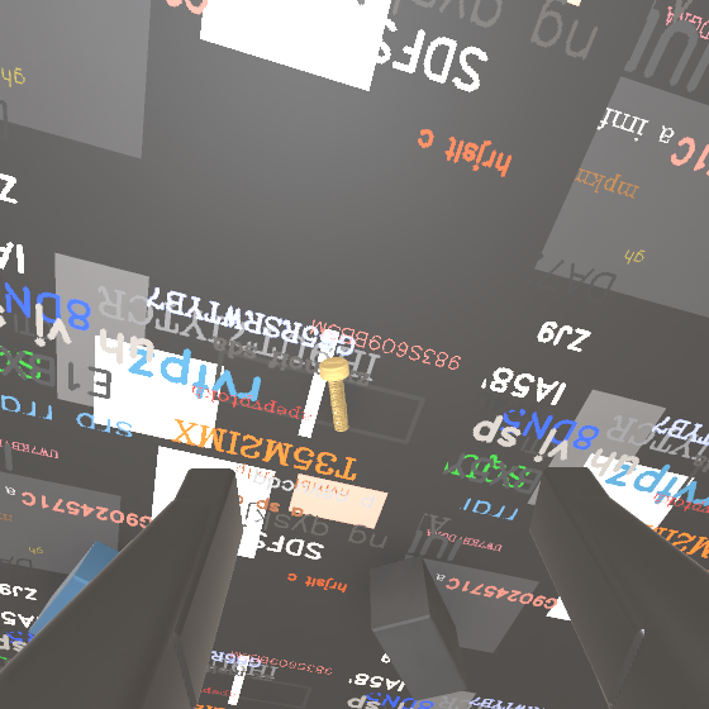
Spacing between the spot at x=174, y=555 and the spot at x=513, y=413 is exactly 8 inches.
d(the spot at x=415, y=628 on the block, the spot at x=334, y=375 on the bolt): 6 inches.
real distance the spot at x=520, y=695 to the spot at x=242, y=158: 16 inches.
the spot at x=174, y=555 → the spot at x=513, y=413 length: 8 inches.
